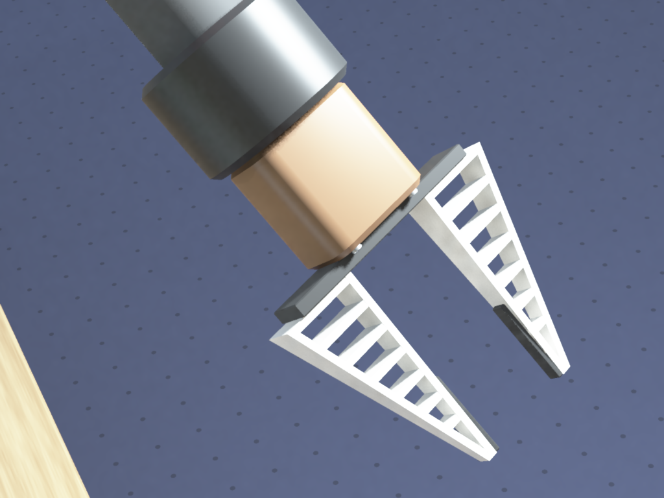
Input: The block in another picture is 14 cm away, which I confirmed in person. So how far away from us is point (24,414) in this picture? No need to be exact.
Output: Approx. 73 cm.
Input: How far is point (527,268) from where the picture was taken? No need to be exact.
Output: Approx. 55 cm.
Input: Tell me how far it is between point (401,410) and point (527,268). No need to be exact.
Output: Approx. 8 cm.
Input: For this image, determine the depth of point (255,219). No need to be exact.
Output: Approx. 191 cm.
